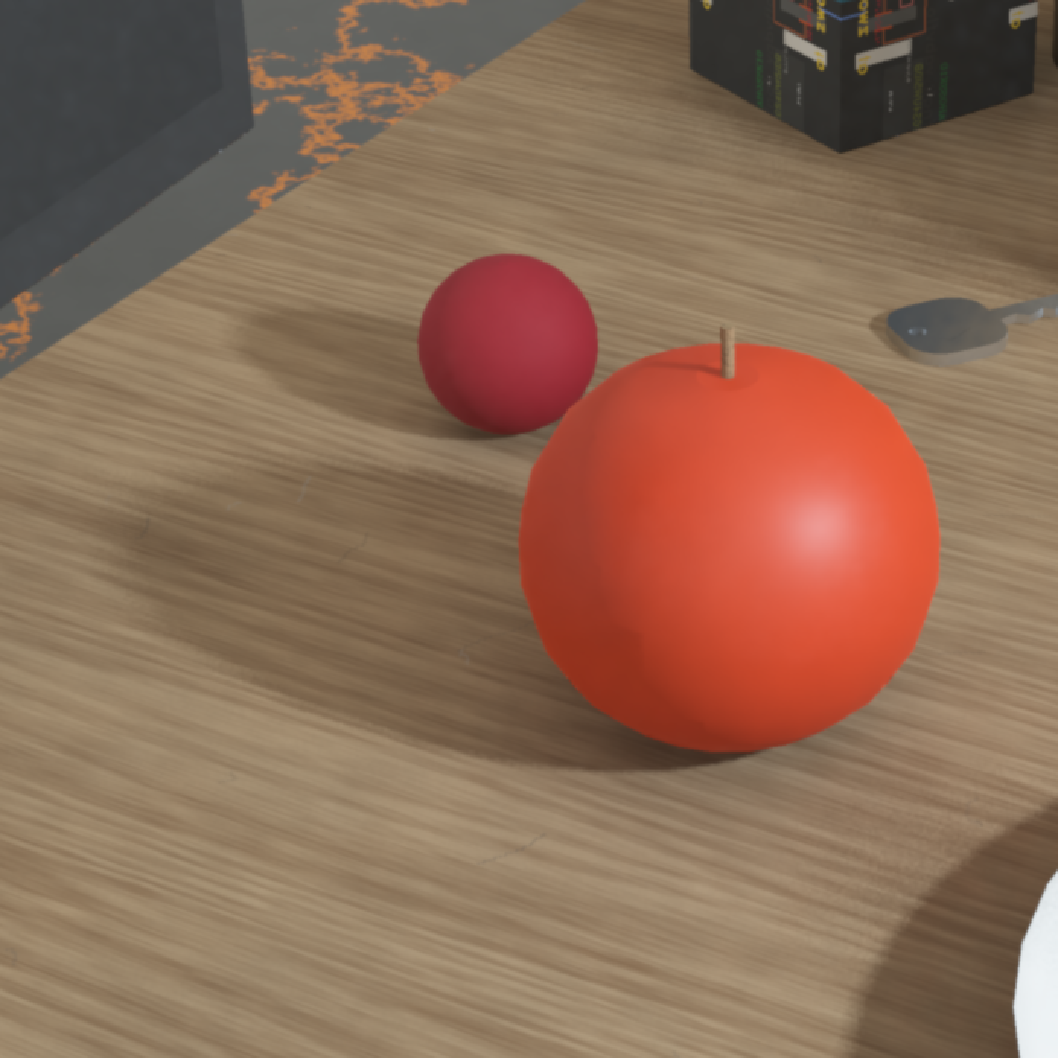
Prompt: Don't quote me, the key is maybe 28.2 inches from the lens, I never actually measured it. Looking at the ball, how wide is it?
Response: 1.5 inches

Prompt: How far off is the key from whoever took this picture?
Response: 28 inches

